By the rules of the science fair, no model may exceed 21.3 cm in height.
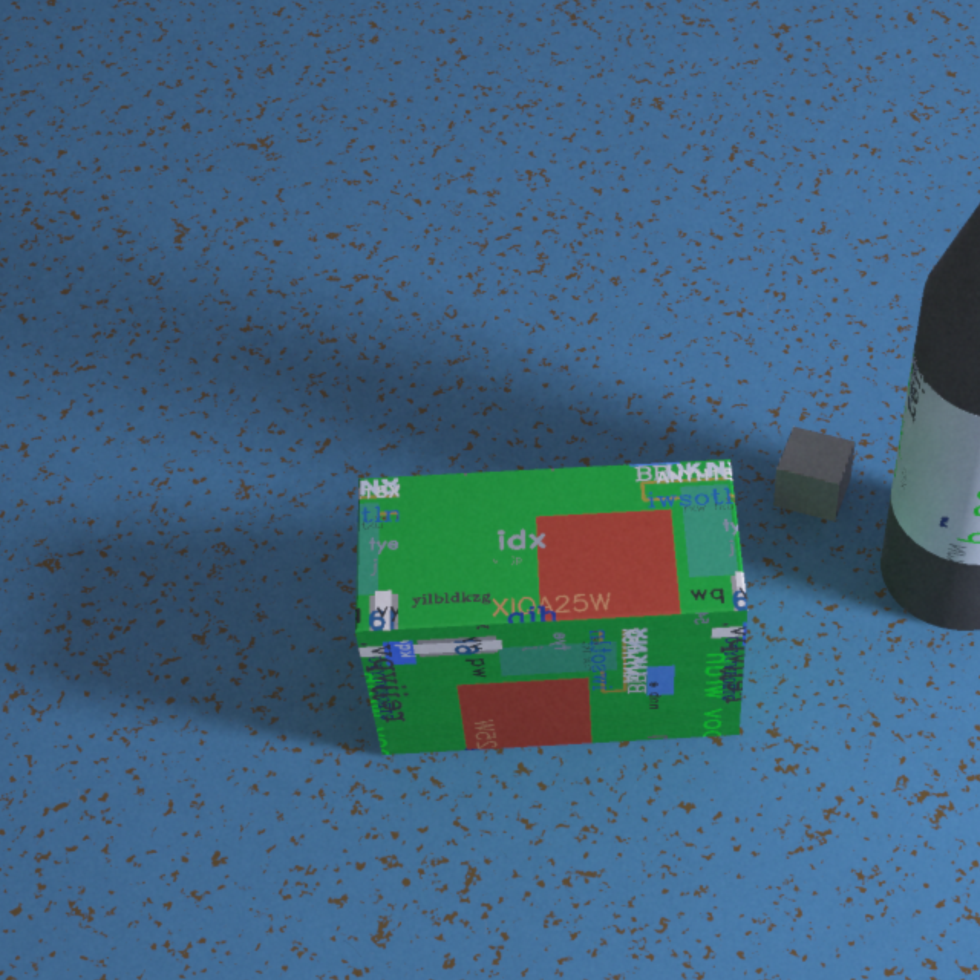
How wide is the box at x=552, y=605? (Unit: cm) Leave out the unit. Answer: 12.7
